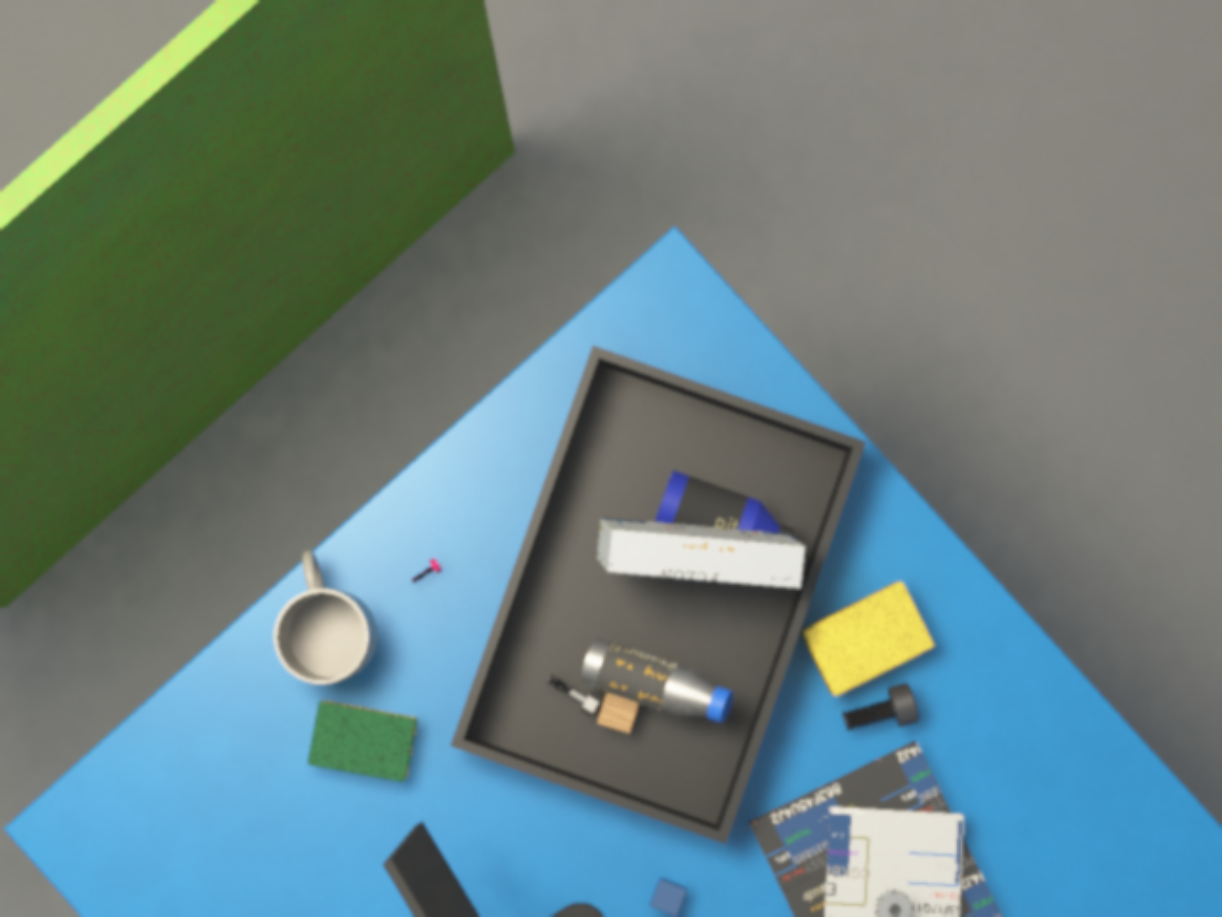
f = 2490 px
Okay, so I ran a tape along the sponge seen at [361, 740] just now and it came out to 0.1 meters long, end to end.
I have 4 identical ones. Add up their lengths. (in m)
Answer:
0.4 meters
